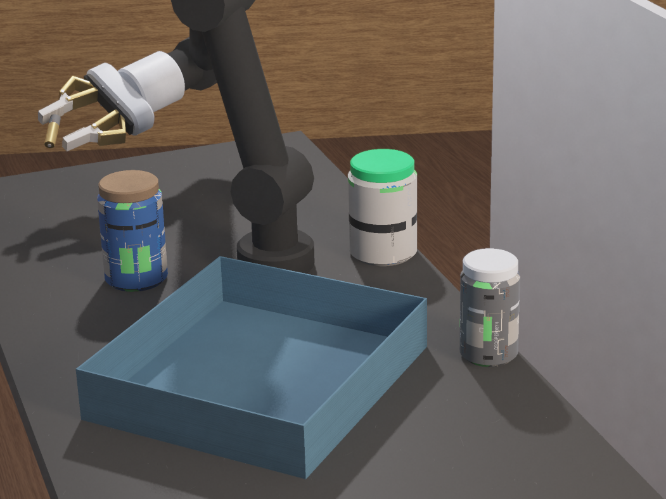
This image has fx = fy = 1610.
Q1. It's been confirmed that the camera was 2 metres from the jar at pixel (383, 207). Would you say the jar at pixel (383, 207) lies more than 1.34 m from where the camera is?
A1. yes

